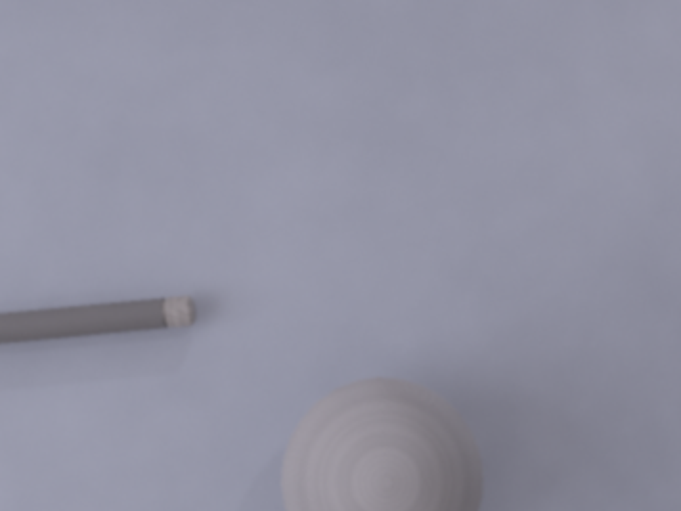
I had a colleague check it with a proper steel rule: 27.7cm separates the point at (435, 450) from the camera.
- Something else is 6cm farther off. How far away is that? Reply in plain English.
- It works out to 33.7cm.
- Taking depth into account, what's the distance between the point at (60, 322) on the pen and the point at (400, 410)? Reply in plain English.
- Straight line: 12.8cm.
